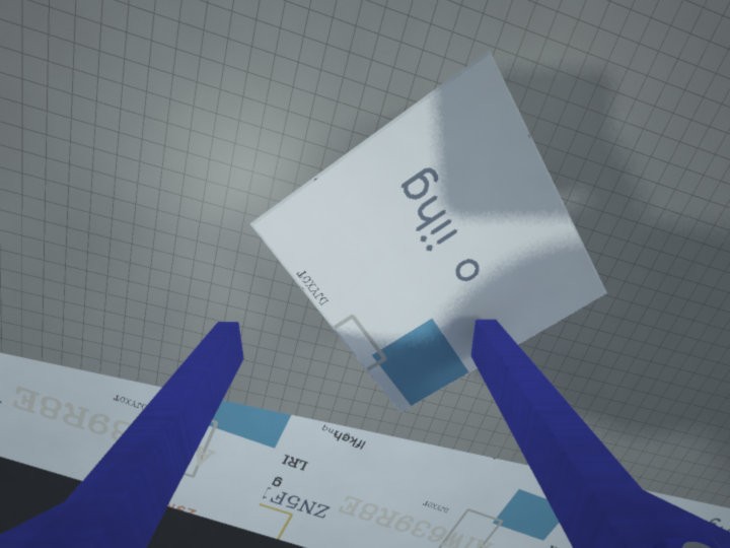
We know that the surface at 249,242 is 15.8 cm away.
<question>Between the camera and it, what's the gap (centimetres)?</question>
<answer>15.8</answer>
